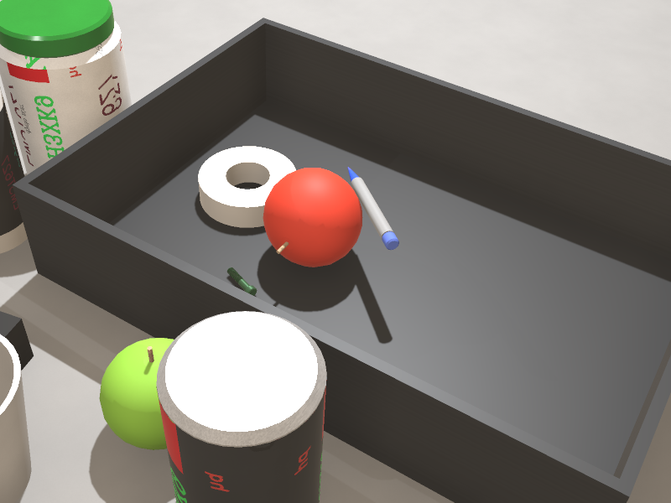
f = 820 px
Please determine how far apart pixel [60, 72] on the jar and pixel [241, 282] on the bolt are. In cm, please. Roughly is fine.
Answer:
17
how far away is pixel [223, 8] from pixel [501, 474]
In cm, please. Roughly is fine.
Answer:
58
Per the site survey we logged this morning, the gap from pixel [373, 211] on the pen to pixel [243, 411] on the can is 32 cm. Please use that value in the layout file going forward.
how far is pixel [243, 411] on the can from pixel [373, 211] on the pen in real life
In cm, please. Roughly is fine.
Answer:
32
